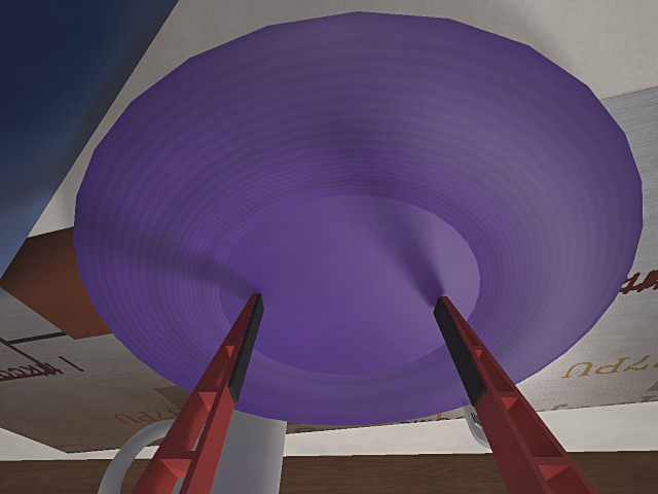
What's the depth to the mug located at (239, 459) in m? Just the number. 0.16
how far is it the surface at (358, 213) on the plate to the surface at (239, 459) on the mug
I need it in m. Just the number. 0.174
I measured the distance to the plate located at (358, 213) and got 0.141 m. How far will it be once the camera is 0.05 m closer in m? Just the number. 0.091
